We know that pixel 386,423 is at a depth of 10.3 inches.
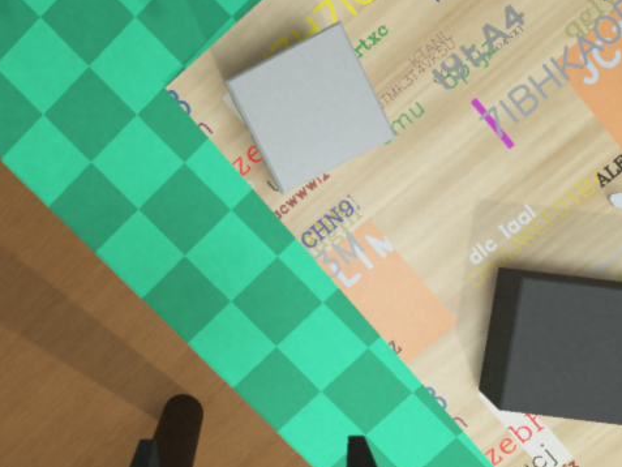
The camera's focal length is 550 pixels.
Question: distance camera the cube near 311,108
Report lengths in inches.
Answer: 7.7 inches

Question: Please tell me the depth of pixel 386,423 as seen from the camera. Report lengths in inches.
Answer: 10.3 inches

